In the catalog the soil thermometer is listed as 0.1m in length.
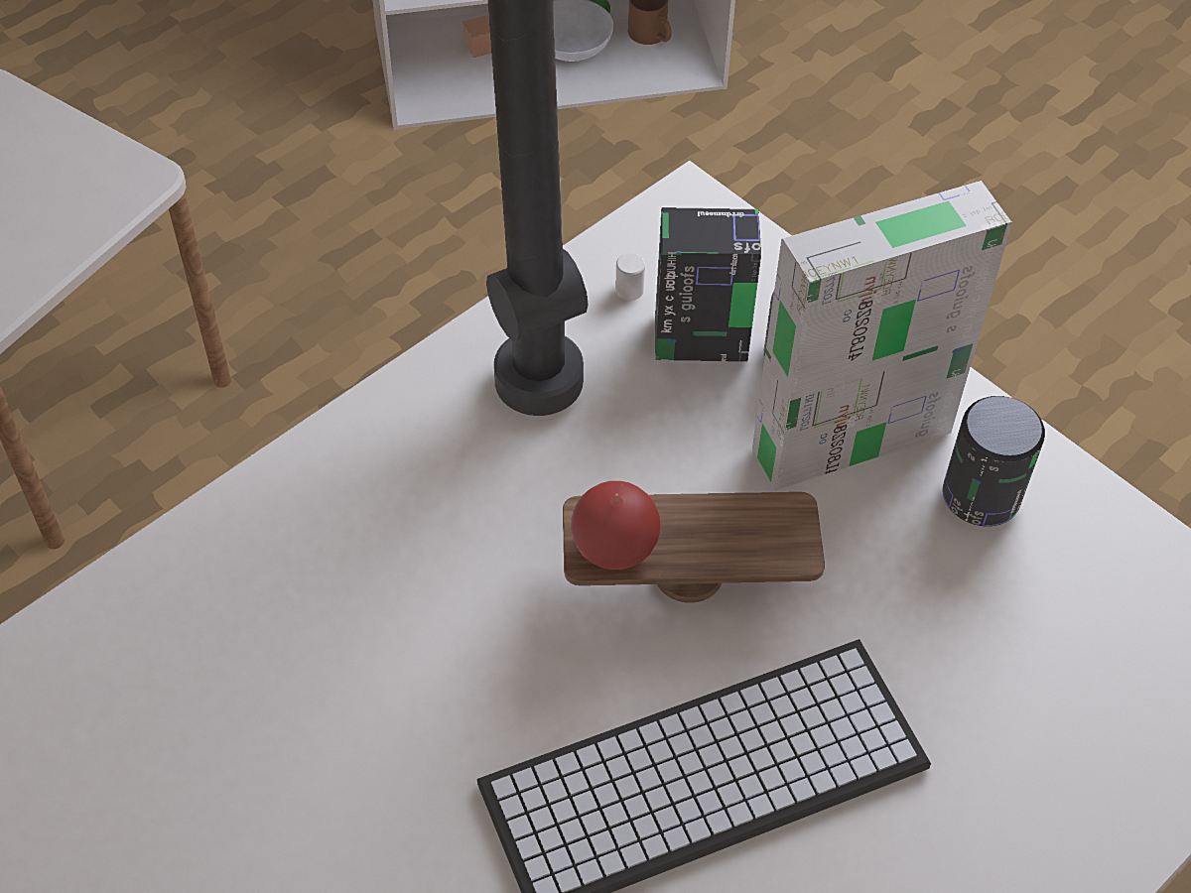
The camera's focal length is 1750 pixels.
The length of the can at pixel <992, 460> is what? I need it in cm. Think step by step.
Distance from the camera ≈ 159.0 cm
Endpoints: (971, 523), (1013, 398)
Apparent size = √((1013 - 971)² + (523 - 398)²) = 132 px
Physical size = distance from the camera · apparent size / focal length = 159.0 · 132 / 1750 = 12.0 cm
